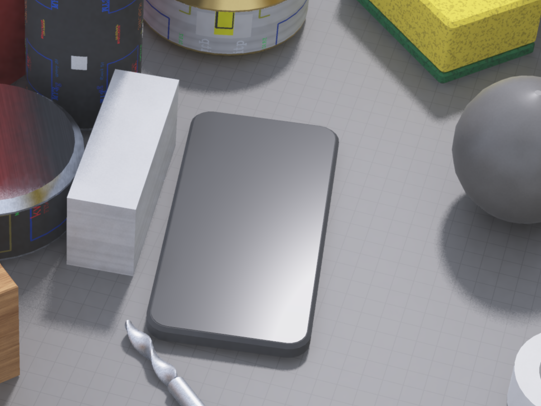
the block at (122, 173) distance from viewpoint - 83 centimetres
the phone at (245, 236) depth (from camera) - 85 centimetres
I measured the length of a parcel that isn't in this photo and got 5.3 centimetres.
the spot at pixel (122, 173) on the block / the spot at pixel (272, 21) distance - 15 centimetres
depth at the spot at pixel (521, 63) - 96 centimetres
